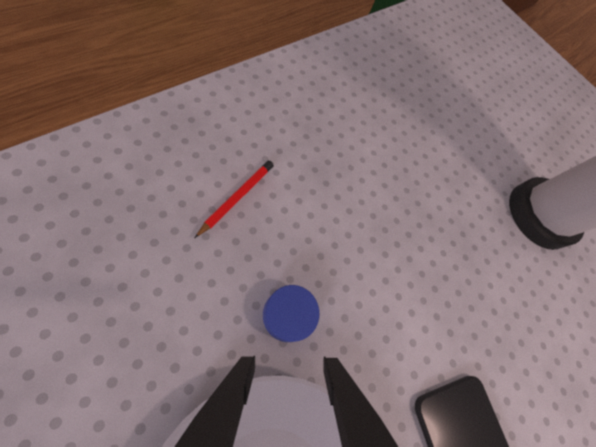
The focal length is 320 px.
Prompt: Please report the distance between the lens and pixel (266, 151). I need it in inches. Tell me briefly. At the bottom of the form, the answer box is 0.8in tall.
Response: The distance from the camera to pixel (266, 151) is 13.2in.

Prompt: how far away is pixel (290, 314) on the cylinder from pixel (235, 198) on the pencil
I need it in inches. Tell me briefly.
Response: Pixel (235, 198) on the pencil and pixel (290, 314) on the cylinder are 4.6in apart.

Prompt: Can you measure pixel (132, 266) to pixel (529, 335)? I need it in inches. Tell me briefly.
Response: The distance from pixel (132, 266) to pixel (529, 335) is 15.4in.

